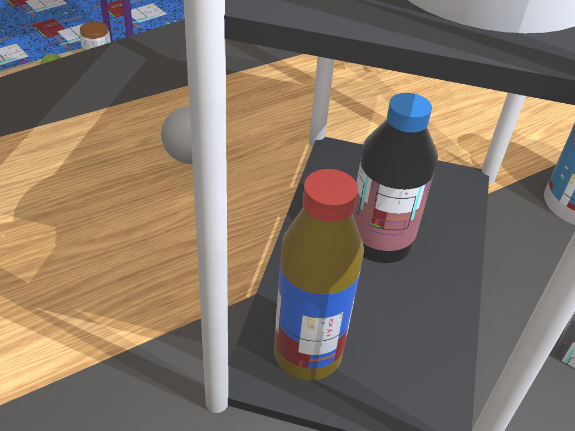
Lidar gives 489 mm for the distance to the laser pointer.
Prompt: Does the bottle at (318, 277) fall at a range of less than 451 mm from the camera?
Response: Yes

